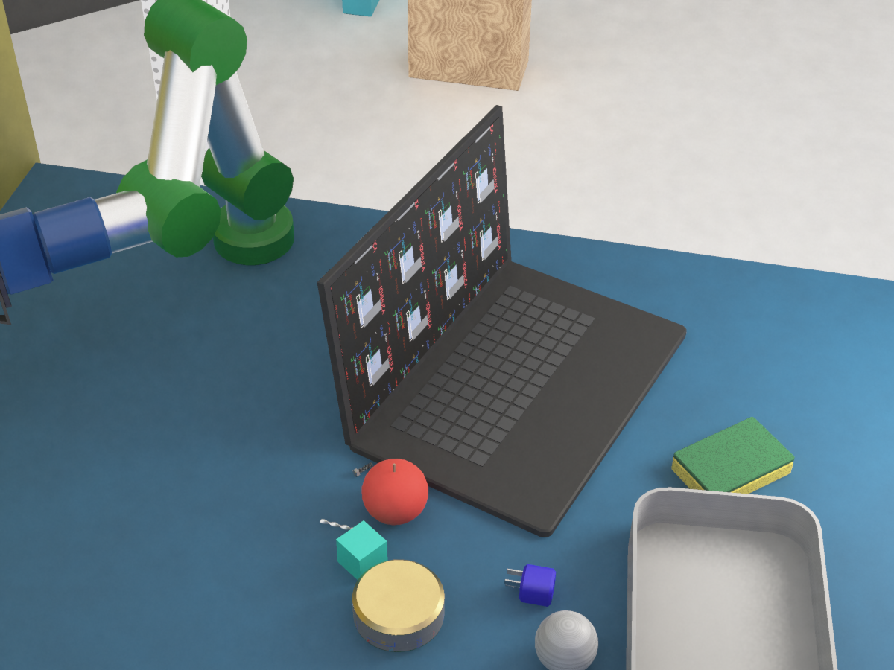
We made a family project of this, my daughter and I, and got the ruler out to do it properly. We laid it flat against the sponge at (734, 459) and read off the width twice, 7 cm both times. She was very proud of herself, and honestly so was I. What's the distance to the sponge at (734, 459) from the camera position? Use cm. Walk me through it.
Actual size = 7.0 cm, as given
Opposite edges: (718, 431), (747, 494)
Size in pixels = √((747 − 718)² + (494 − 431)²) = 69 px
Focal length ≈ 1380 px
Depth = focal length × actual size ÷ size in pixels = 1380 × 7.0 ÷ 69 = 140.0 cm
